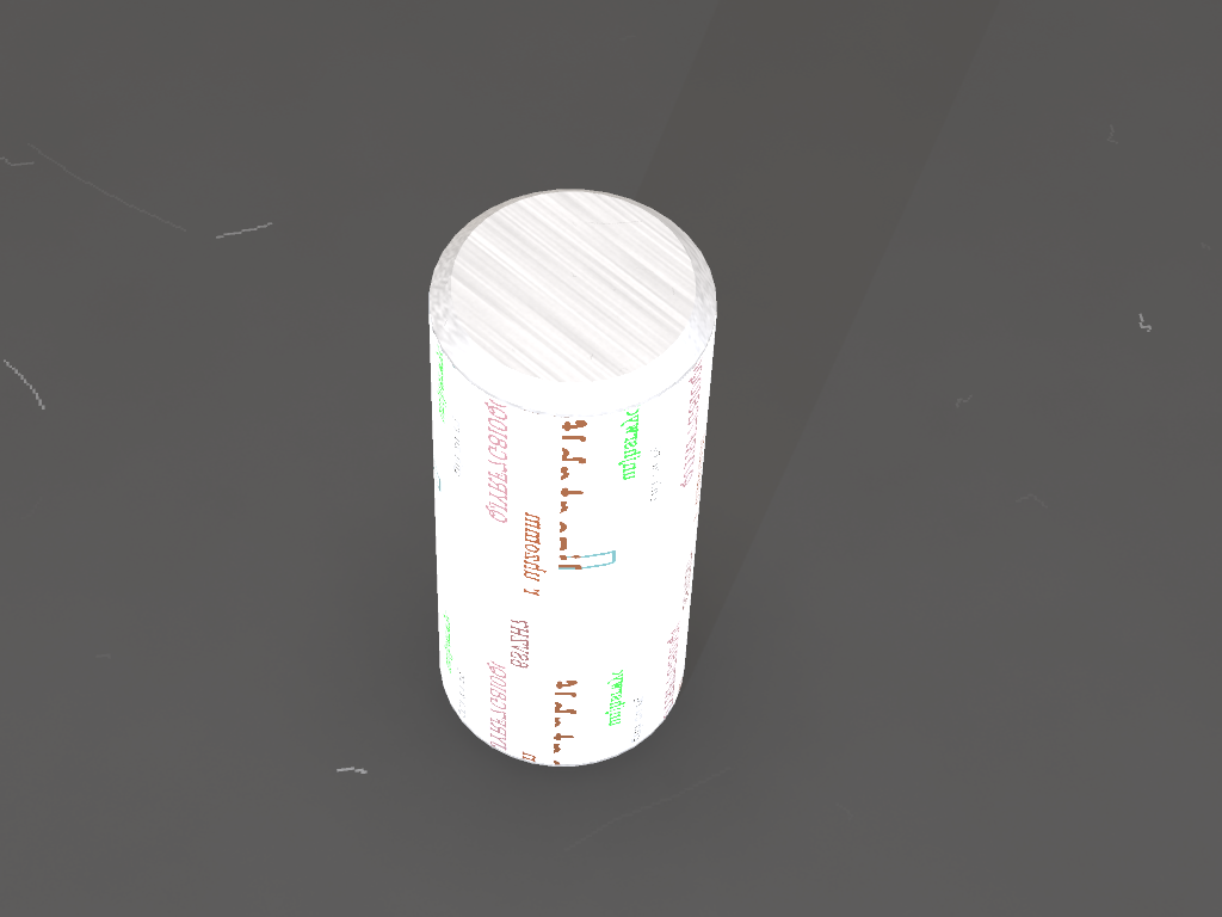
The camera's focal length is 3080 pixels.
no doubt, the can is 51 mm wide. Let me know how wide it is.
51 mm
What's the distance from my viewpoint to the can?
Depth: 560 mm.
